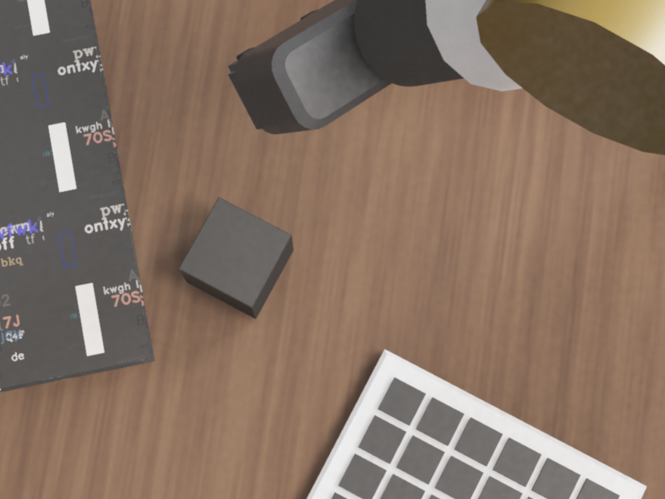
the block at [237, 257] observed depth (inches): 23.2
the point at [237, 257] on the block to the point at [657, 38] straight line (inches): 12.2
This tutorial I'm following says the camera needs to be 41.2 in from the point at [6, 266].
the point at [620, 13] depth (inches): 12.1
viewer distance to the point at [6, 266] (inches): 24.1
